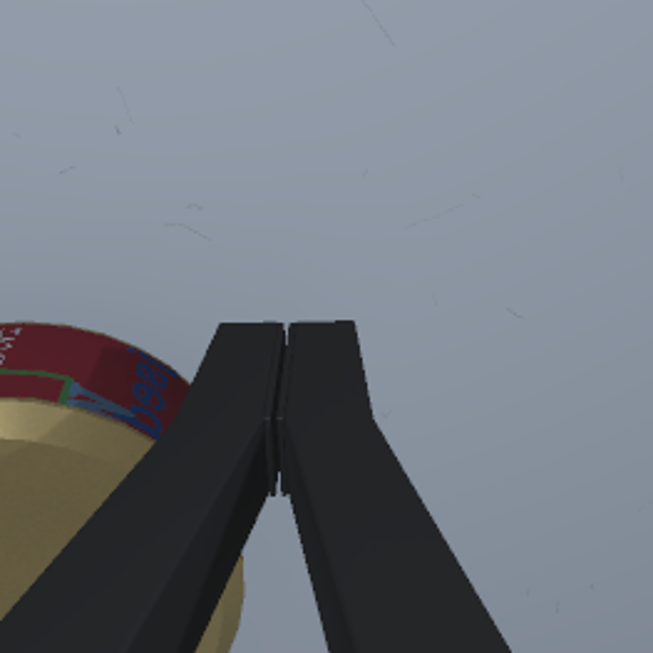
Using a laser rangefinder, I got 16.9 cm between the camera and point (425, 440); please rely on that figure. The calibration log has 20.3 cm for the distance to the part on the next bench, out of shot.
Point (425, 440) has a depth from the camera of 16.9 cm.
